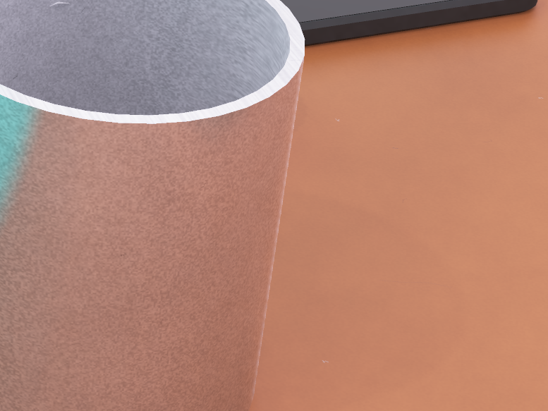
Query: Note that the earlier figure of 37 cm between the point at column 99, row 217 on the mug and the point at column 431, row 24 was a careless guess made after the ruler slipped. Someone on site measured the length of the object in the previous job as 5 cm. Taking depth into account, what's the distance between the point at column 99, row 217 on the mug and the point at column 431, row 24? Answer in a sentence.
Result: Taking depth into account, the point at column 99, row 217 on the mug and the point at column 431, row 24 are 25 cm apart.
